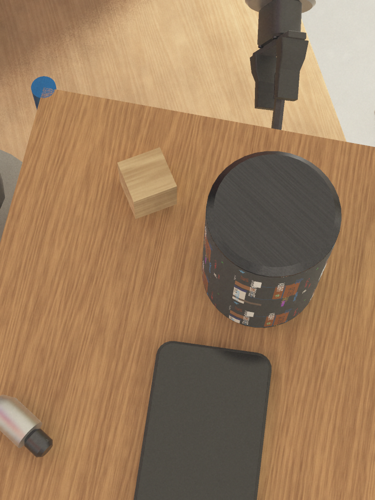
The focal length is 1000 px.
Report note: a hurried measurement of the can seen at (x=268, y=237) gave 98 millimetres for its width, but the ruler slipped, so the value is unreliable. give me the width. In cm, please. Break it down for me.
Distance: about 54.9 cm
Edge pixels: (205, 214), (326, 263)
Size in pixels = sqrt((326 - 205)^2 + (263 - 214)^2) = 131 px
Real size = distance * size in pixels / focal length = 54.9 * 131 / 1000 = 7.2 cm
